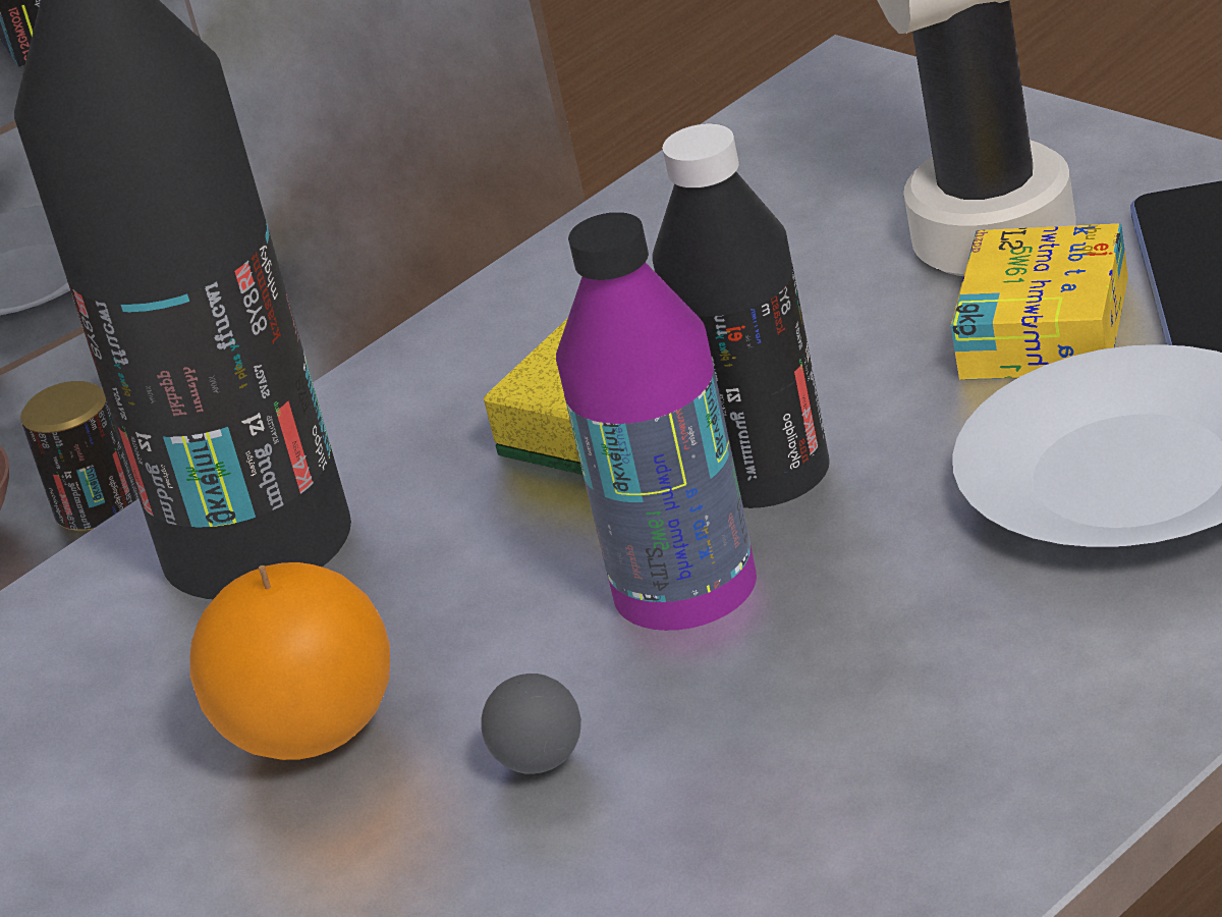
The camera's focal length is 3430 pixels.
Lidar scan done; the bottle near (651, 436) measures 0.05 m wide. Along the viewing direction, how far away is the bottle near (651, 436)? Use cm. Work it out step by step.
Physical span = 5.0 cm (your figure)
Edge pixels: (575, 437), (720, 403)
Span in the image = √((720 - 575)² + (437 - 403)²) = 149 px
Distance from the camera = focal length × physical span / span in the image = 3430 × 5.0 / 149 = 115.1 cm
